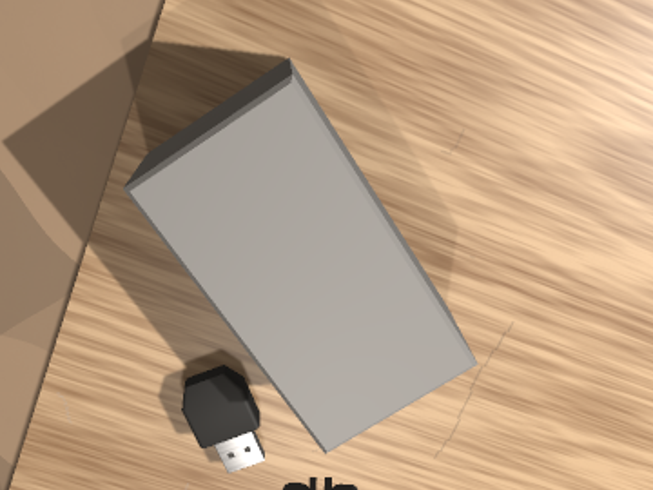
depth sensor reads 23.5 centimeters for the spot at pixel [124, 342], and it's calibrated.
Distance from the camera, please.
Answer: The stated value is 23.5 centimeters.
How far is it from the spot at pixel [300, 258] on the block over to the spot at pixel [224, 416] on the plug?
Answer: Straight line: 6.9 centimeters.
